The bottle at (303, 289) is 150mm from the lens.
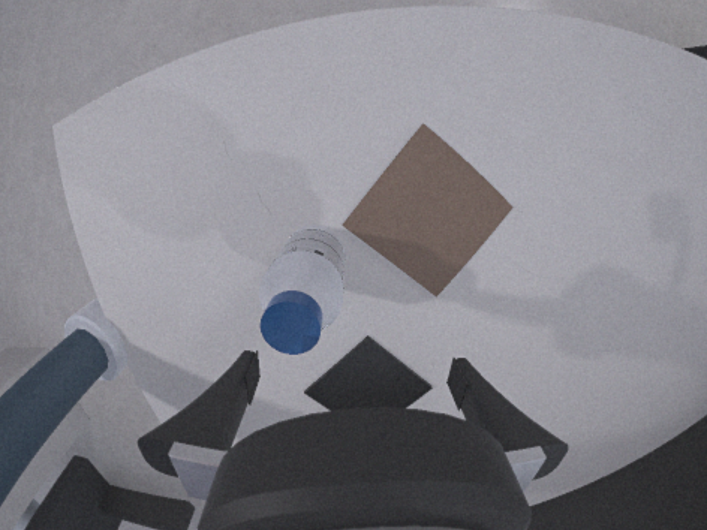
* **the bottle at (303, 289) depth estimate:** 150mm
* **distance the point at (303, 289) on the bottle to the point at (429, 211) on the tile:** 122mm
